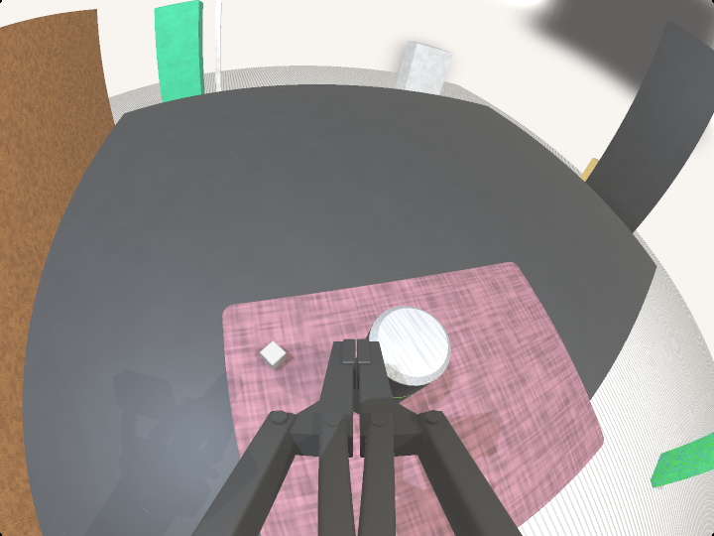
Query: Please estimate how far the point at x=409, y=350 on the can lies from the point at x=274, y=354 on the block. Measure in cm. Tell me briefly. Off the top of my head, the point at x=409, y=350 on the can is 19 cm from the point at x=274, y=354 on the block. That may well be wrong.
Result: About 15 centimeters.
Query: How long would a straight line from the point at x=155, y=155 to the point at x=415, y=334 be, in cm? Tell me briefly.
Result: Estimated: 63.2 centimeters.
